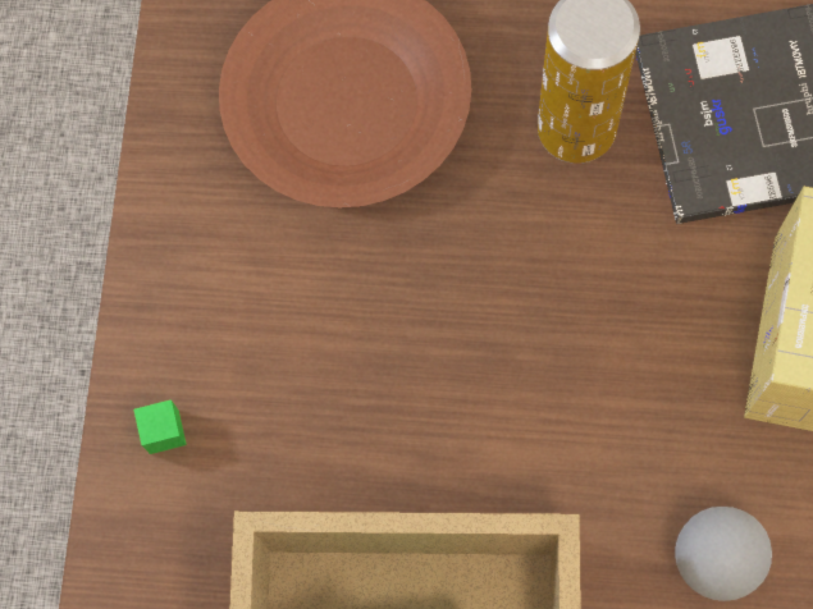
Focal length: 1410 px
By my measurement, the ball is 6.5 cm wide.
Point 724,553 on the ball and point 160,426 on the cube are 42.7 cm apart.
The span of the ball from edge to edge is 6.5 cm.
